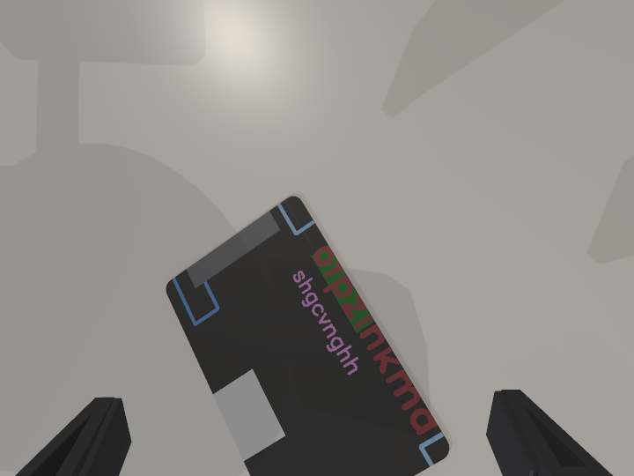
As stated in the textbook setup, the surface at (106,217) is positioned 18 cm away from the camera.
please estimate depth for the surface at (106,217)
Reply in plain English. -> The surface at (106,217) is at a depth of 18 cm.
